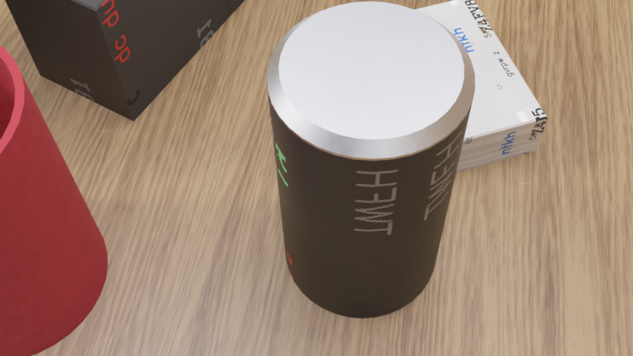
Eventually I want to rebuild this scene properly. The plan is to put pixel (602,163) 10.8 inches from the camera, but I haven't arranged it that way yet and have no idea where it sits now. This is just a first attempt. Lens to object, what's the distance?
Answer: 14.4 inches
